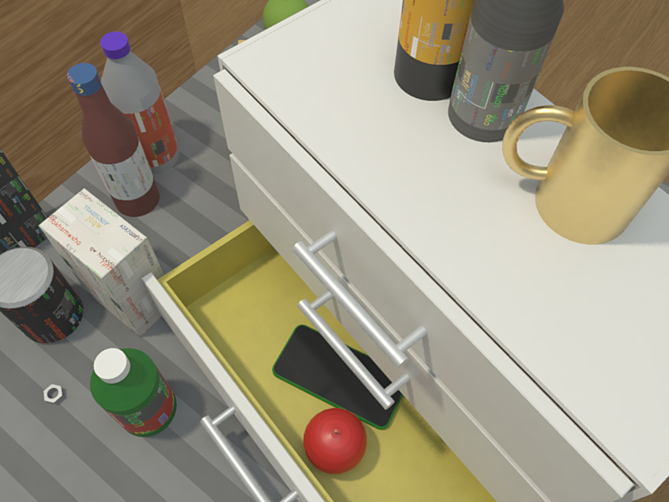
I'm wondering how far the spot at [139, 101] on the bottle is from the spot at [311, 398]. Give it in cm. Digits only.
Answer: 40.6
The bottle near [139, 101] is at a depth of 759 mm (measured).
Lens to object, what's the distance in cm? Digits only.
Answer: 75.9
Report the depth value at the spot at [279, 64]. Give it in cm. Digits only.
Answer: 53.4
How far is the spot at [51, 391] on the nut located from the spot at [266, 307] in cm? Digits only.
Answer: 25.7
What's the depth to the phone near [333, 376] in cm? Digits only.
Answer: 72.3
